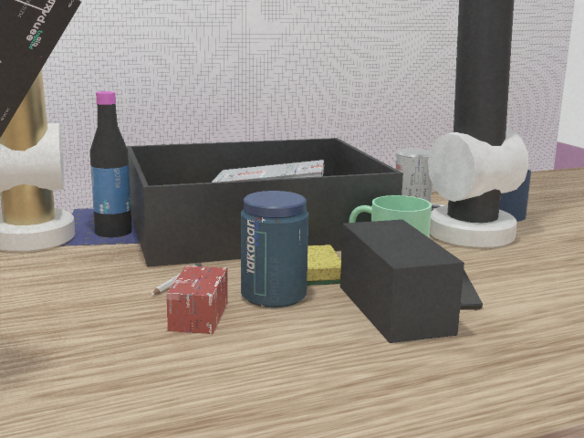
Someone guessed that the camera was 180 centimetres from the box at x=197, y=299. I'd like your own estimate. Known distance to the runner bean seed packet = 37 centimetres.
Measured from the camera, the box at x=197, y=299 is 84.6 centimetres away.
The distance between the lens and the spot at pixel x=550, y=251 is 116.3 centimetres.
